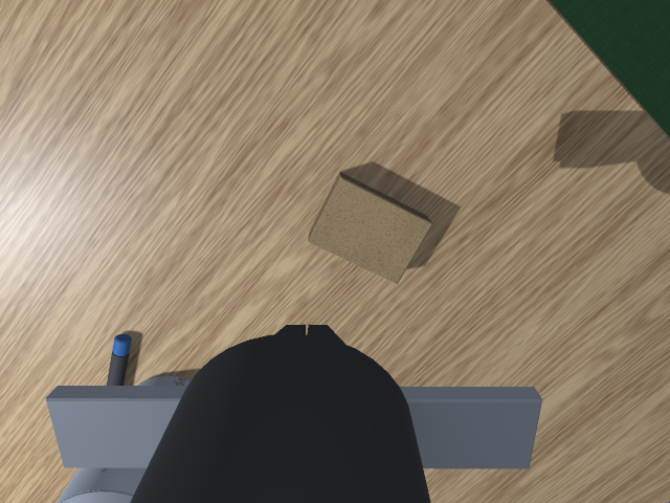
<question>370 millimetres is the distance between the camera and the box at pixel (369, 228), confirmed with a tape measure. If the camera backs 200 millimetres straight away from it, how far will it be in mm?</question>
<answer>570</answer>
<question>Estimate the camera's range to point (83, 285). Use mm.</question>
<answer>413</answer>
